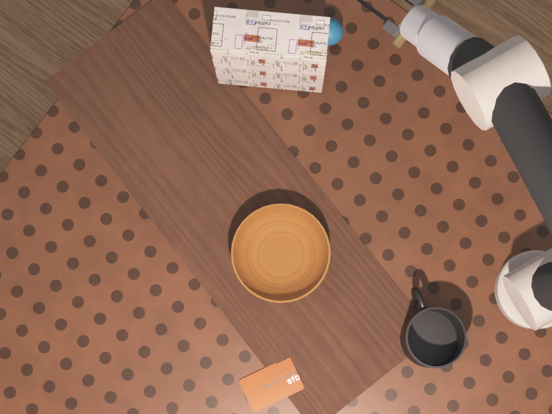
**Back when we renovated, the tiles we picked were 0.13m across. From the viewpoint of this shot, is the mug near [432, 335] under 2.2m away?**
yes

